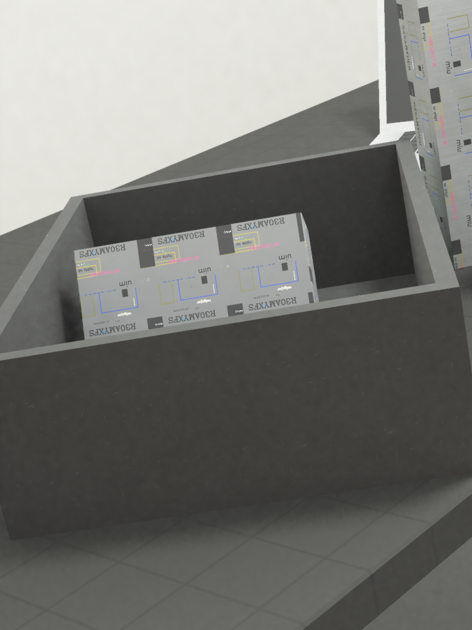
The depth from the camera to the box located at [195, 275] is 1.01 m.
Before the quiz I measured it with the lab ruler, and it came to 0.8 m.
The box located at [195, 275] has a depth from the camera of 0.8 m.
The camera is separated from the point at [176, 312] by 0.8 m.
